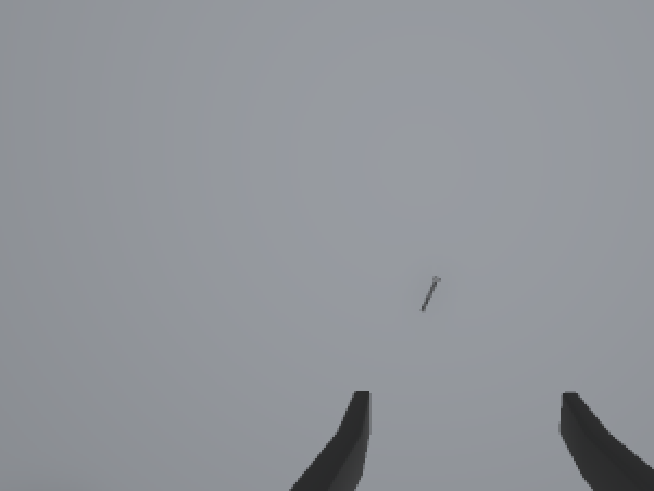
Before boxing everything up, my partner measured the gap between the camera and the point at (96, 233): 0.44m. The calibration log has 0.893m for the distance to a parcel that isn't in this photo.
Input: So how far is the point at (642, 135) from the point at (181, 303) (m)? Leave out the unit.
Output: 0.386
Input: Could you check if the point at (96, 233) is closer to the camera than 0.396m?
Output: no
